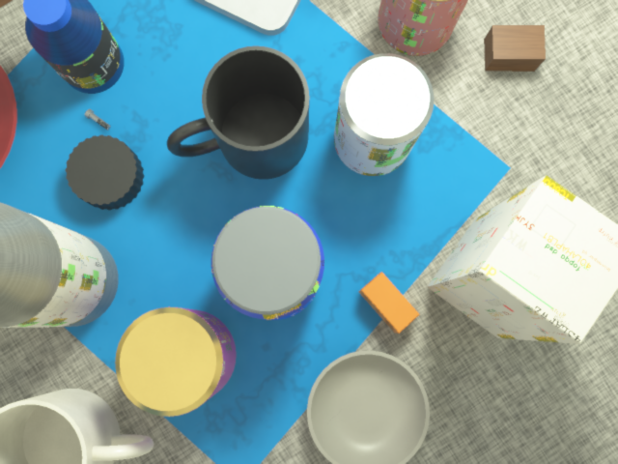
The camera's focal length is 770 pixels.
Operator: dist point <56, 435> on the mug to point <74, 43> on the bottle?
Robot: 31 cm
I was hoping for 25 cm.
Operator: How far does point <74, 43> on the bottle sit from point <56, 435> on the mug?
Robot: 31 cm
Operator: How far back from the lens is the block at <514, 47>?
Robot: 63.7 cm
